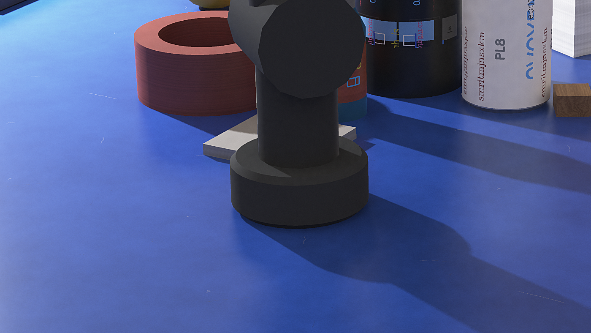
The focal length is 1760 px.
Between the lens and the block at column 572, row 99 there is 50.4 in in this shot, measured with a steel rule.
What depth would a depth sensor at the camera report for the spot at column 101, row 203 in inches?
about 45.6 in
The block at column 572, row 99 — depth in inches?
50.4 in
